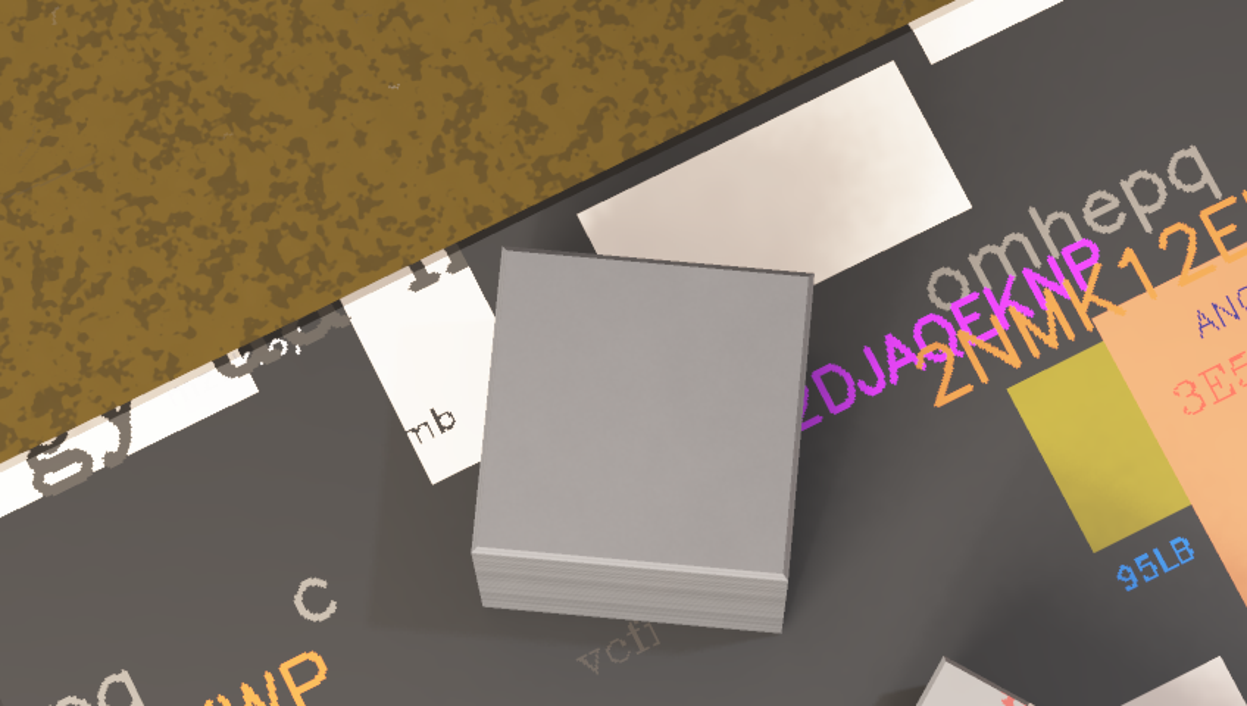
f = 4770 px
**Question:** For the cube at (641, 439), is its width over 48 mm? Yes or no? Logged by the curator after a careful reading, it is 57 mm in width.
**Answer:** Yes

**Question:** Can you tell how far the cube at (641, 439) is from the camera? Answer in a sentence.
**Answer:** The camera is 864 mm from the cube at (641, 439).

